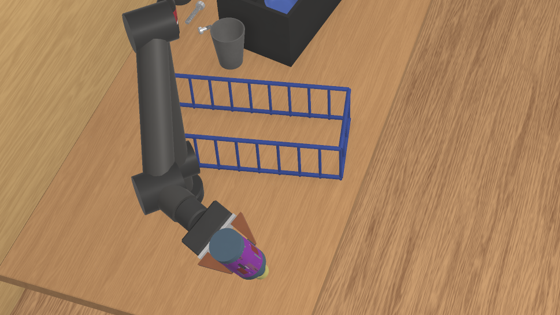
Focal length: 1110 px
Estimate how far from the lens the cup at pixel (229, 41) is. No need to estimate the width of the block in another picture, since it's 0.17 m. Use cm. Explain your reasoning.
Physical size ≈ 7.1 cm
Edge pixels: (213, 43), (243, 43)
Size in pixels = 243 - 213 = 30 px
Distance = focal length · physical size / size in pixels = 1110 · 7.1 / 30 = 262.7 cm
